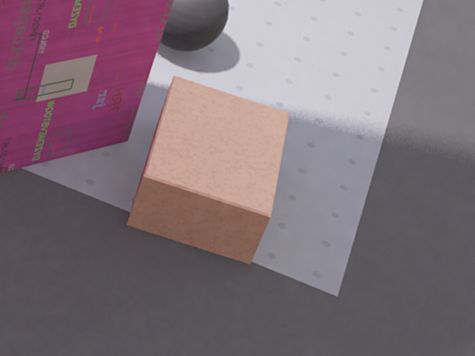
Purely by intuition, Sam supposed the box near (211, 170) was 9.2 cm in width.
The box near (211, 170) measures 5.2 cm across.
